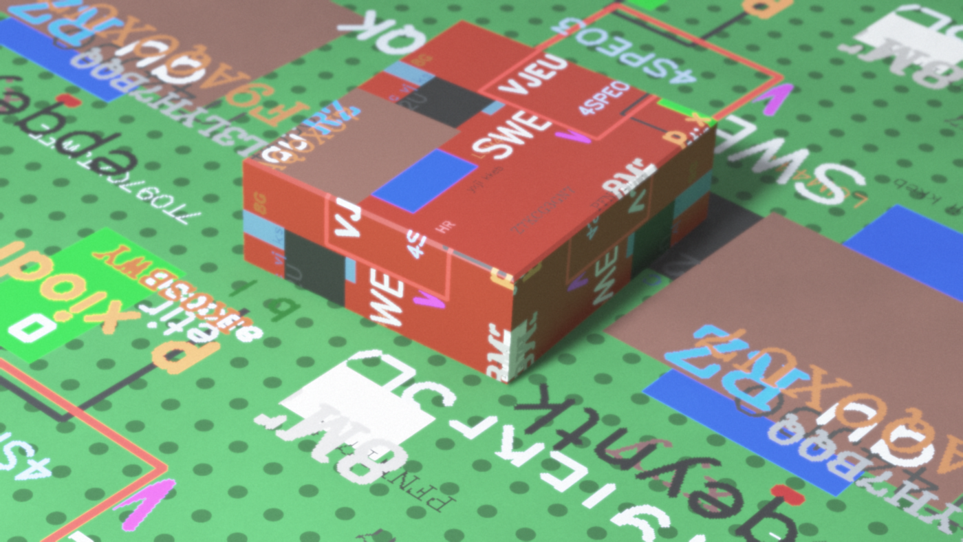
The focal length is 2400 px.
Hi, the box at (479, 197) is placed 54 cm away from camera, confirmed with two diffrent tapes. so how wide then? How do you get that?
Distance from the camera ≈ 54.0 cm, as given
Edge pixels: (317, 113), (645, 268)
Size in the image = √((645 - 317)² + (268 - 113)²) = 363 px
True size = distance from the camera × size in the image / focal length = 54.0 × 363 / 2400 = 8.2 cm
